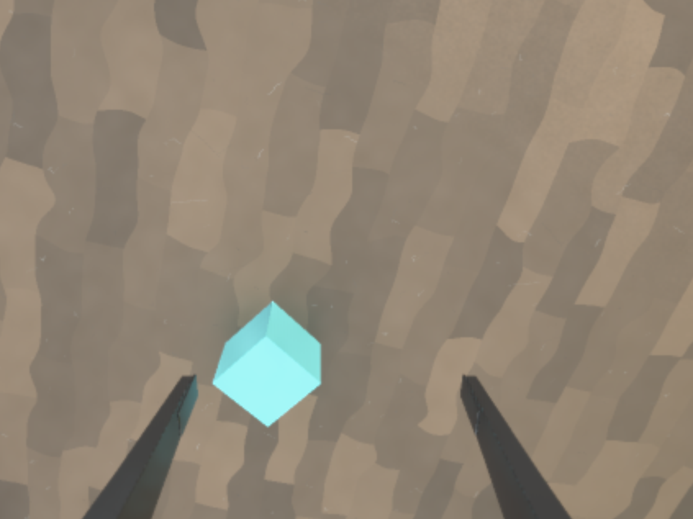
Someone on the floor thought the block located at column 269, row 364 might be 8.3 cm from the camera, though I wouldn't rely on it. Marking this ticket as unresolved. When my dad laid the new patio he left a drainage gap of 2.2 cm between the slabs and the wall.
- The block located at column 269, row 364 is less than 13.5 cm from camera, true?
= no
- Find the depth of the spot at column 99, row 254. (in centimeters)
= 23.5
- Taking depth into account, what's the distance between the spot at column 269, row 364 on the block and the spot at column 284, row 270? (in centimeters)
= 4.6
